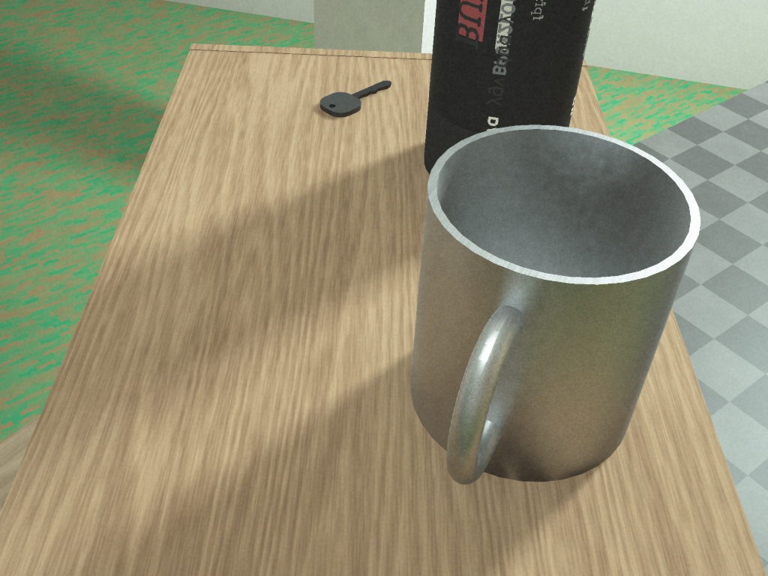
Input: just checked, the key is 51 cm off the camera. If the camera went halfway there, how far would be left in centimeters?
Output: 25.5 cm
